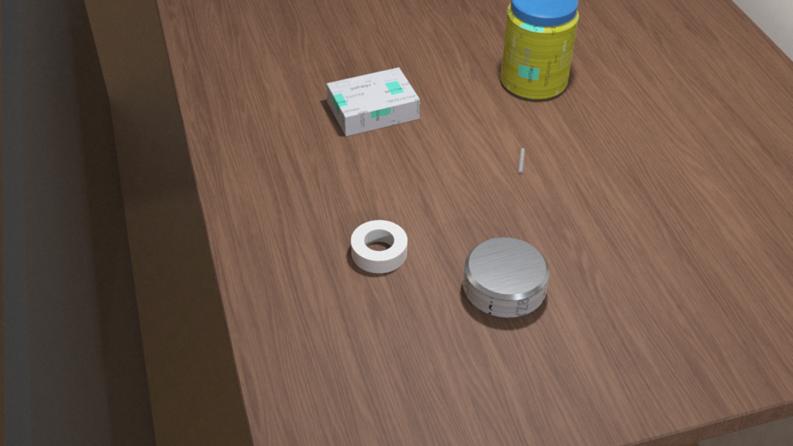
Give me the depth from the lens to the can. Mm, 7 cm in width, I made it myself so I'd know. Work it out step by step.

Physical span = 7.0 cm (your figure)
Opposite edges: (464, 273), (548, 281)
Apparent span = √((548 − 464)² + (281 − 273)²) = 84 px
Focal length ≈ 950 px
Distance from the camera = focal length × physical span / apparent span = 950 × 7.0 / 84 = 79.2 cm
